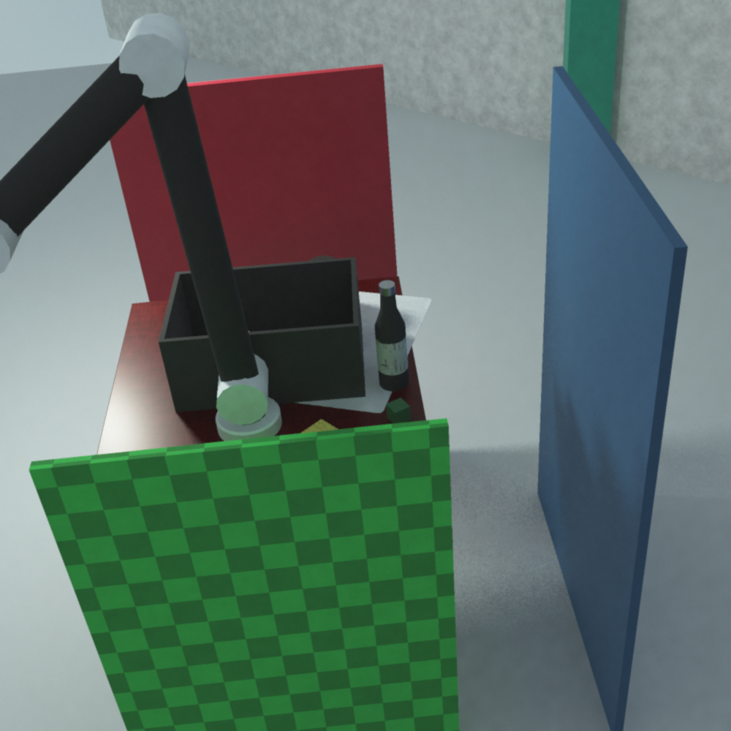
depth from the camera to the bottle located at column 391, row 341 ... 187 cm
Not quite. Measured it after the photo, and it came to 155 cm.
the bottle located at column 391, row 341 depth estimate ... 155 cm
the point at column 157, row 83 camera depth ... 119 cm
